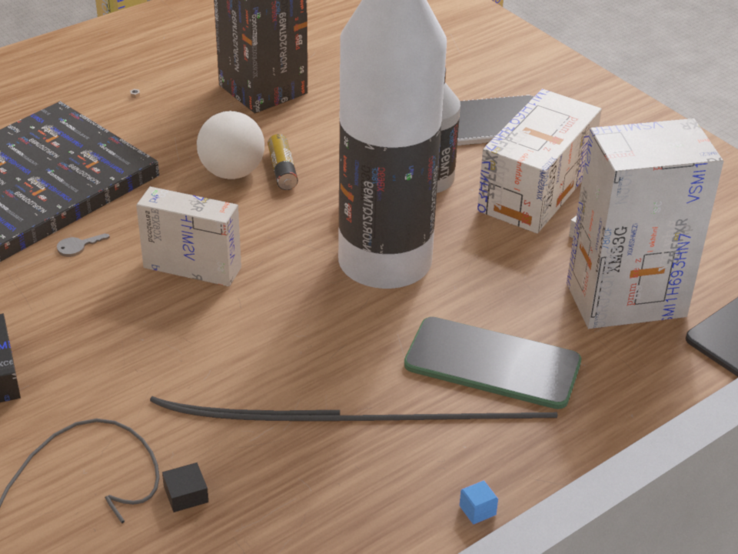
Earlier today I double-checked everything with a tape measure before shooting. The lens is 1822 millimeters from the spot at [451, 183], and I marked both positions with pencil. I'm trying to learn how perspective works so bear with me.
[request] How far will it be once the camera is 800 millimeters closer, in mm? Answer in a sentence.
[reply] Going by the figure you gave, it's 1022 millimeters.
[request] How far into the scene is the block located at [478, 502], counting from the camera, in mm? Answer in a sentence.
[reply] That's 1354 millimeters.
